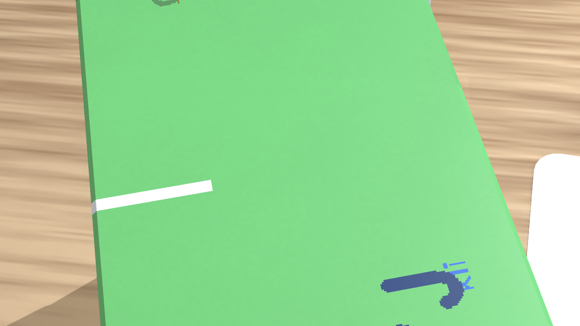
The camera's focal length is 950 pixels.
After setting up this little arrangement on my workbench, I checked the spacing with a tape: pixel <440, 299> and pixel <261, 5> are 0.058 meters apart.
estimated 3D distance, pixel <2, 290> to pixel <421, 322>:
0.351 meters
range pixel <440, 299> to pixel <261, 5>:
0.058 meters
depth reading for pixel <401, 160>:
0.133 meters
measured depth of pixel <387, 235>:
0.126 meters
